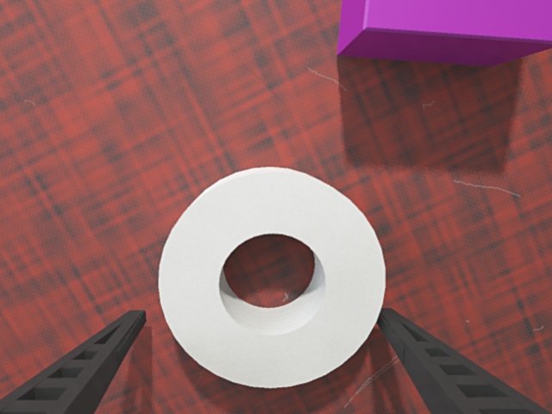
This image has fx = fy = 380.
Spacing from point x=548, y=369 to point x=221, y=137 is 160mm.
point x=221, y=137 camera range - 135mm
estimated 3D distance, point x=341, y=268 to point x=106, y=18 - 115mm
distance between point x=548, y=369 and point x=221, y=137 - 160mm
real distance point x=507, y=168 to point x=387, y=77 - 56mm
